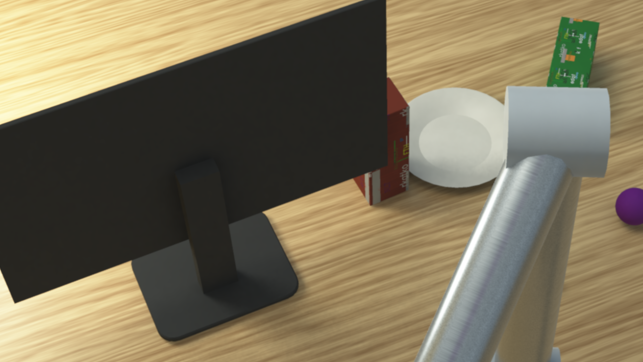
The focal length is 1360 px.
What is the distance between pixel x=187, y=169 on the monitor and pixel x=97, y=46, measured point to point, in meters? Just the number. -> 0.6
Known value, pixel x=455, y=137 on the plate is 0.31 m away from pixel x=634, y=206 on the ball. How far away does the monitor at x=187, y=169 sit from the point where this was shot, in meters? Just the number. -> 1.8
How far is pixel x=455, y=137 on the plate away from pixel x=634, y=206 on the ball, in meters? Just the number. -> 0.31
